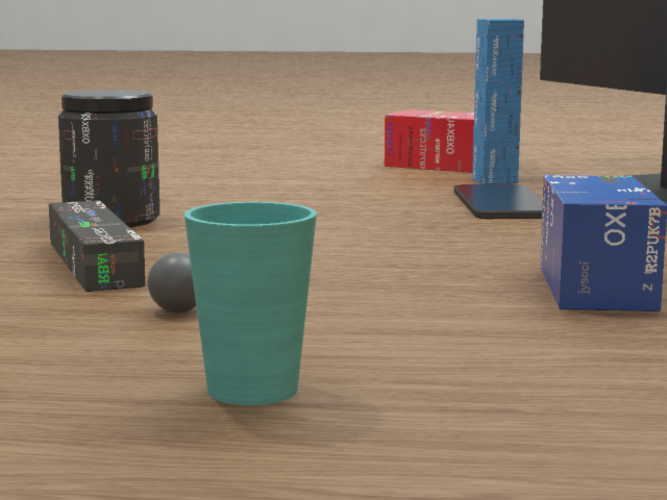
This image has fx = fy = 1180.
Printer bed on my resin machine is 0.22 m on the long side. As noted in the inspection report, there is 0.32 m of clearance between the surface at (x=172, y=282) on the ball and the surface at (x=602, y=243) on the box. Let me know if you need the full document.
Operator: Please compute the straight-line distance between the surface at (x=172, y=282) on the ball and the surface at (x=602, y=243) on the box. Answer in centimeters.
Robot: 32 centimeters.
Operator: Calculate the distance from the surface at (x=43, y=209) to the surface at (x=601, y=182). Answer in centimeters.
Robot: 63.4 centimeters.
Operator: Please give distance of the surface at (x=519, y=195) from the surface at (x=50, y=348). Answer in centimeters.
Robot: 70.2 centimeters.
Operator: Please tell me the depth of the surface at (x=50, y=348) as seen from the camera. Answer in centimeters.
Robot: 78.9 centimeters.
